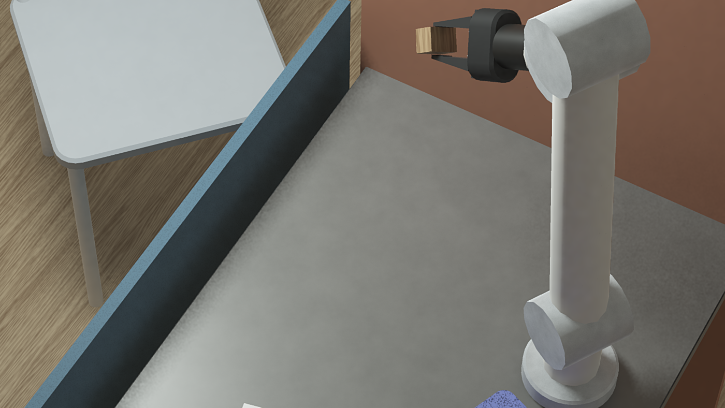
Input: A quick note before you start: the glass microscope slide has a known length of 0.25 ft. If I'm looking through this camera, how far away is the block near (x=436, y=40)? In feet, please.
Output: 10
